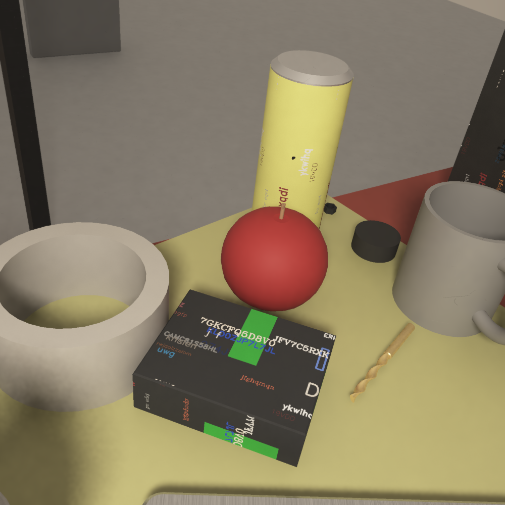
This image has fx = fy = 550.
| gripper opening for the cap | 3.3 cm |
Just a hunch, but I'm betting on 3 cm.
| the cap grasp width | 3.3 cm |
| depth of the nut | 45.4 cm |
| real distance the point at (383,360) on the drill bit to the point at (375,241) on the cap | 10.7 cm |
